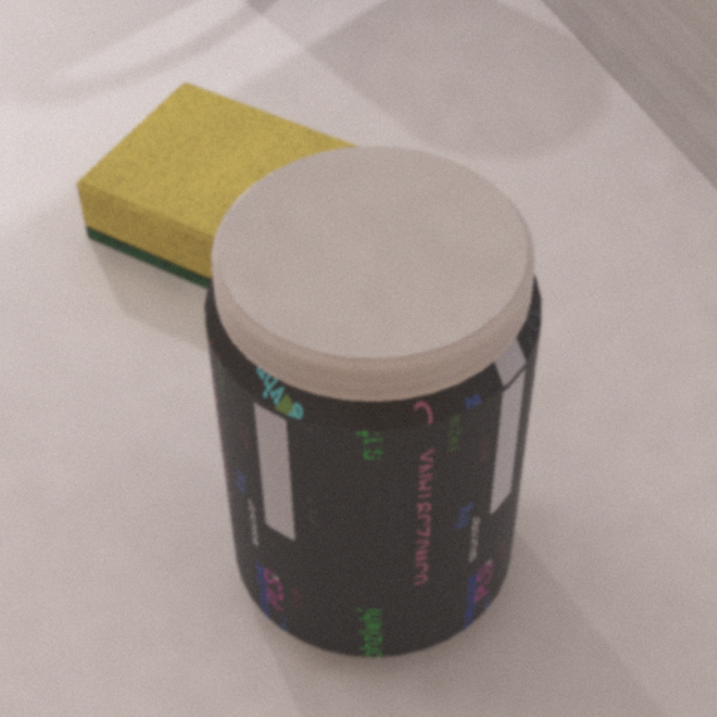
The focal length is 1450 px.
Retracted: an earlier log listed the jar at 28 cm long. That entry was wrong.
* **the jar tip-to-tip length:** 14.8 cm
